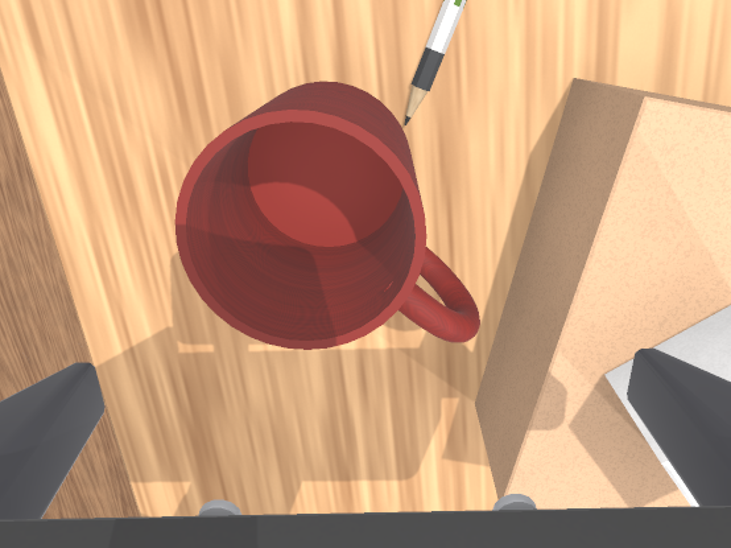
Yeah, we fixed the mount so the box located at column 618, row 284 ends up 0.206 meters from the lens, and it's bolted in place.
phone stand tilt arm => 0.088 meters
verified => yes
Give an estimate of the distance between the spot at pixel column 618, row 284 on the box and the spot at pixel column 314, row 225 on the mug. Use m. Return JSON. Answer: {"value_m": 0.132}
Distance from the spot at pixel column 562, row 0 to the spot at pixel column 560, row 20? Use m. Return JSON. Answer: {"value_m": 0.007}
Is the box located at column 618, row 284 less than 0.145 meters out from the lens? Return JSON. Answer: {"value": false}
